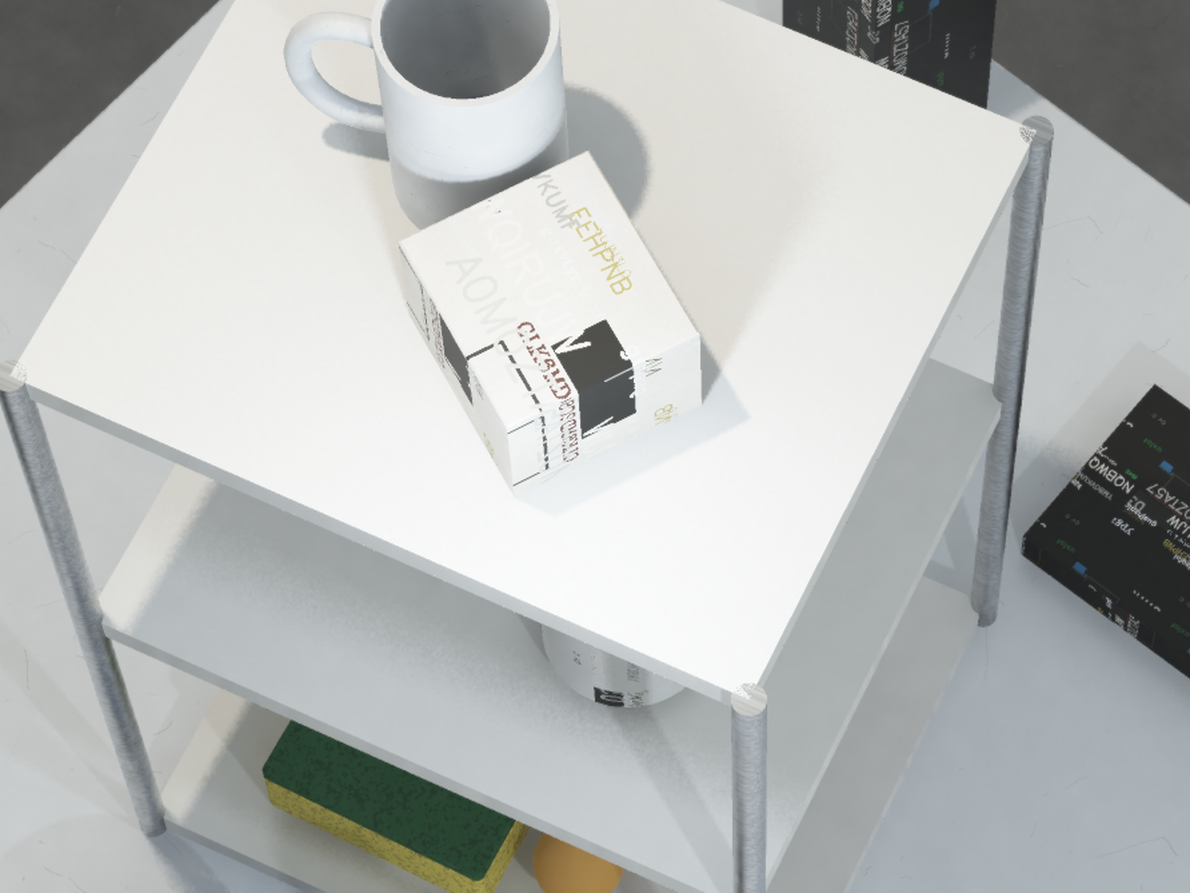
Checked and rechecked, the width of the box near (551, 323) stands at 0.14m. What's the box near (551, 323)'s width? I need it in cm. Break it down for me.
Actual span ~ 14.0 cm (given)
Answer: 14.0 cm
